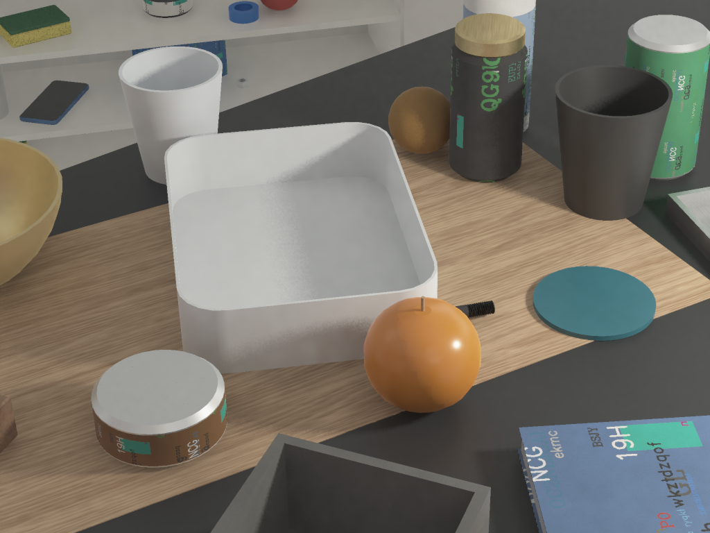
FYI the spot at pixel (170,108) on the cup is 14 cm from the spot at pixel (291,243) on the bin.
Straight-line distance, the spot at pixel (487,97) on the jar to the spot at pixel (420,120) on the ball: 7.1 cm.
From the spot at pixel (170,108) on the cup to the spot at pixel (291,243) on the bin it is 14 cm.
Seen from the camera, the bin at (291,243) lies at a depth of 105 cm.
